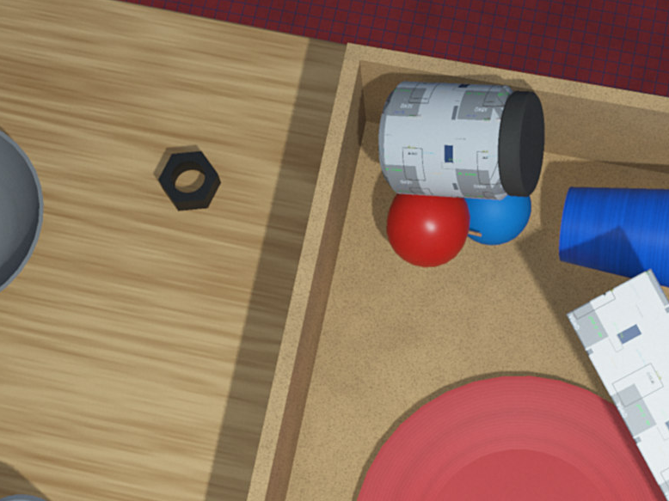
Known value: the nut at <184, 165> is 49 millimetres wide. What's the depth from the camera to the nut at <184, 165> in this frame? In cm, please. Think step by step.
Real span = 4.9 cm (your figure)
Edges: (167, 196), (212, 165)
Span in pixels = sqrt((212 - 167)^2 + (196 - 165)^2) = 55 px
Focal length: about 1780 px
Depth = focal length * real span / span in pixels = 1780 * 4.9 / 55 = 158.6 cm
